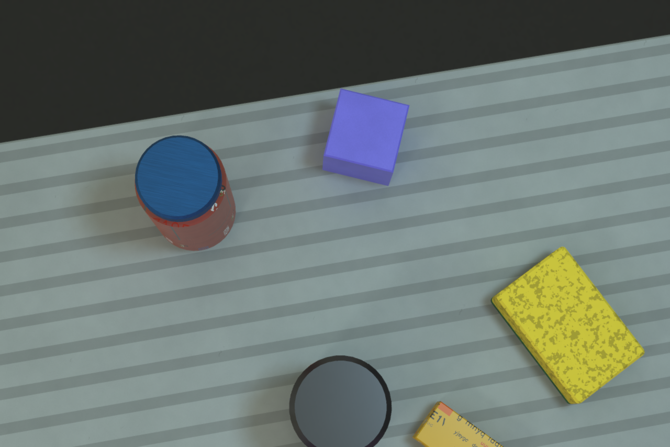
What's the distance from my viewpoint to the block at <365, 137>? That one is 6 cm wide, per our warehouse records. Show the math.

True size: about 6.0 cm (given)
Edges: (330, 128), (399, 145)
Size in the image = sqrt((399 - 330)^2 + (145 - 128)^2) = 71 px
Focal length: about 1200 px
Depth = focal length * true size / size in the image = 1200 * 6.0 / 71 = 101.4 cm
